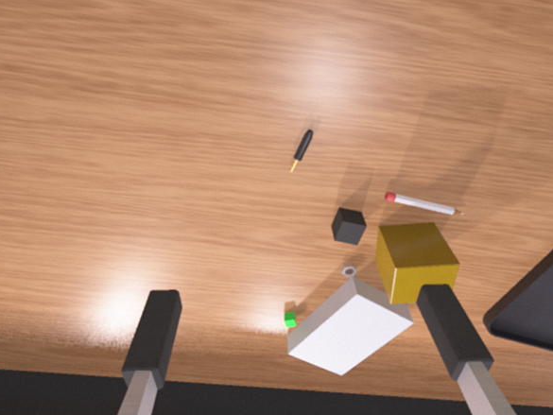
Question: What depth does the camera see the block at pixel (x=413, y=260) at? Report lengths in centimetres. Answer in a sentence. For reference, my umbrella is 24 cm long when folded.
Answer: The depth of the block at pixel (x=413, y=260) is 41 cm.

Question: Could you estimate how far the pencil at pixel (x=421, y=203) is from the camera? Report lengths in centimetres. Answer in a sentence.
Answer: The pencil at pixel (x=421, y=203) sits 44 cm from the camera.

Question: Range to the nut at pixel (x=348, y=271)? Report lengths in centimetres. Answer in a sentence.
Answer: The distance from the camera to the nut at pixel (x=348, y=271) is 51 cm.

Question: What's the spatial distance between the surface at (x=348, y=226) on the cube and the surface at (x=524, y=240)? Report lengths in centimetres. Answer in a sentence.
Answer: From the surface at (x=348, y=226) on the cube to the surface at (x=524, y=240) it is 26 cm.

